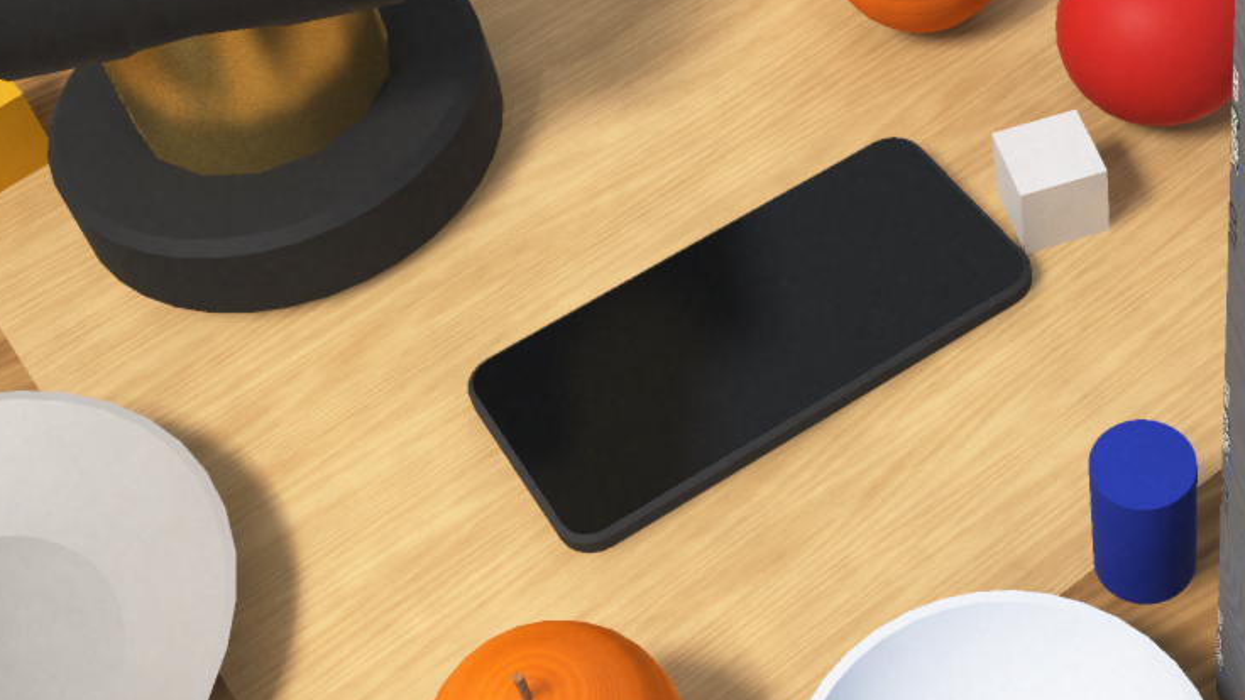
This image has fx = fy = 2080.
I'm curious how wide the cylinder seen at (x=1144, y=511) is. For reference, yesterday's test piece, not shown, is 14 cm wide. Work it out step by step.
Depth ≈ 52.3 cm
Edges: (1091, 512), (1196, 512)
Size in the image = 1196 − 1091 = 105 px
True size = depth × size in the image / focal length = 52.3 × 105 / 2080 = 2.6 cm
